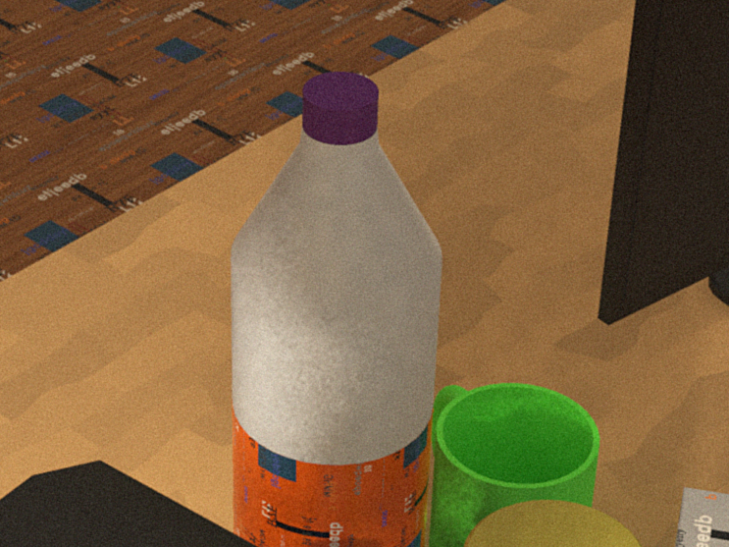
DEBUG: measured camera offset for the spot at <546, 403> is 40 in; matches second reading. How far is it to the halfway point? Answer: Going by the figure you gave, it's 20 in.
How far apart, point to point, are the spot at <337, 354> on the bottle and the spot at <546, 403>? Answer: 8 in
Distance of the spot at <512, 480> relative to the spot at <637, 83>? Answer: 8.4 in
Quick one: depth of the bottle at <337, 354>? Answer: Depth: 33.1 in.
